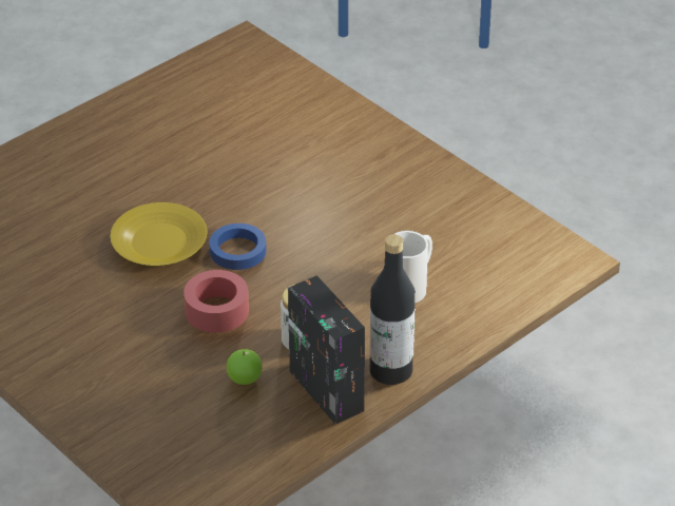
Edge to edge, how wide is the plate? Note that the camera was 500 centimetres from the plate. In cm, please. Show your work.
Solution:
Depth = 500.0 cm (as stated)
Edge pixels: (111, 234), (206, 234)
Apparent span = 206 - 111 = 95 px
Focal length: about 1960 px
True span = depth * apparent span / focal length = 500.0 * 95 / 1960 = 24.2 cm
